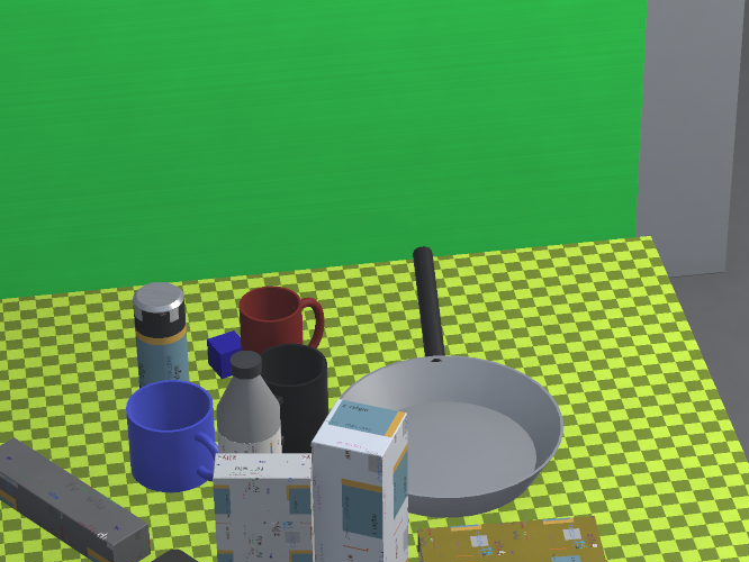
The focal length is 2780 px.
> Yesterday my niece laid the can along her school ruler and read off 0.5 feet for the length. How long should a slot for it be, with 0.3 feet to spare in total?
0.8 feet
